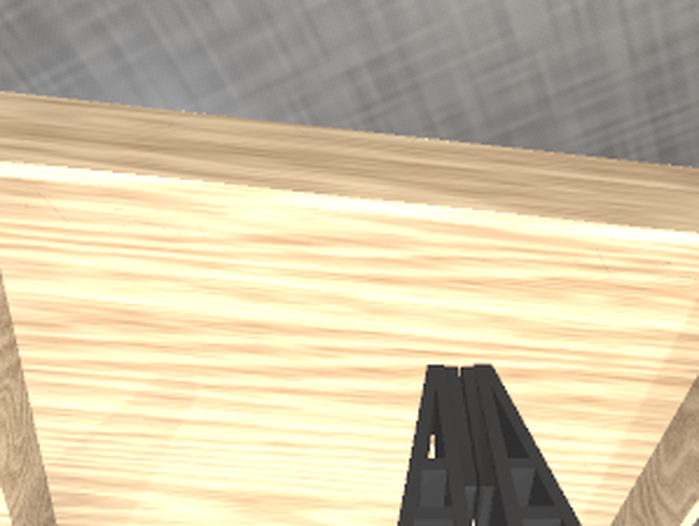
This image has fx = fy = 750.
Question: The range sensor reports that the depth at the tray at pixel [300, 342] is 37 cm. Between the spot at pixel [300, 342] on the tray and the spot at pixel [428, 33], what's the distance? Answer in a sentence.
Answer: Measured in 3D, the distance from the spot at pixel [300, 342] on the tray to the spot at pixel [428, 33] is 16 cm.

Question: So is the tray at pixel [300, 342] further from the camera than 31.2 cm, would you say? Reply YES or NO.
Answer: YES

